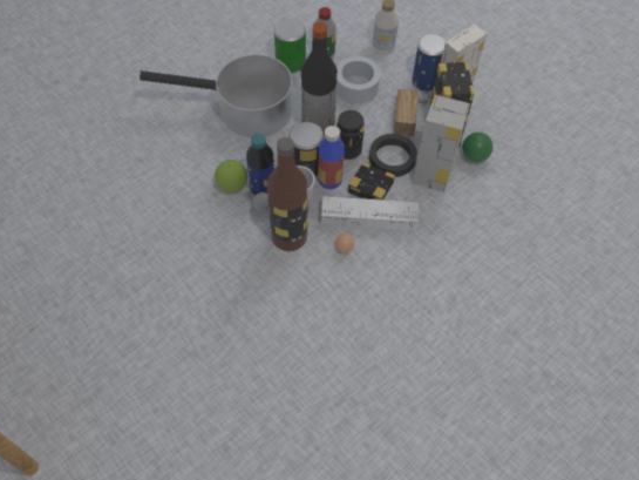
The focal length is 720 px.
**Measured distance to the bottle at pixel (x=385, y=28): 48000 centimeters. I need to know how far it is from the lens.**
It looks closer to 170 centimeters, so I'd double-check that 48000 centimeters.

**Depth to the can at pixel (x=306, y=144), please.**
149 centimeters

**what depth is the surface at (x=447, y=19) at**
185 centimeters

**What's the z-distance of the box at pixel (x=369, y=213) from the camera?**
149 centimeters

